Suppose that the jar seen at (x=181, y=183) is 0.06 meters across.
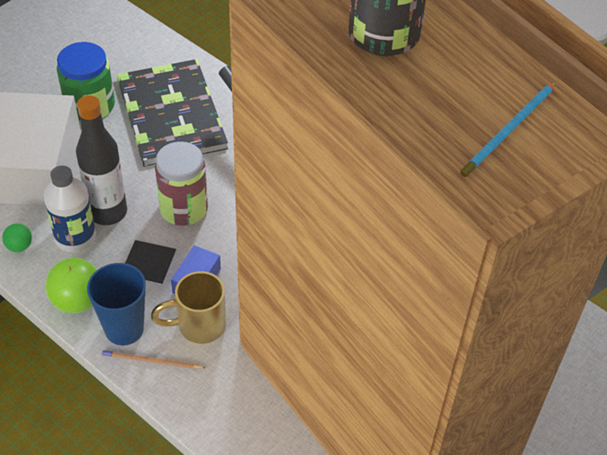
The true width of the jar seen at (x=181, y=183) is 0.06 meters.
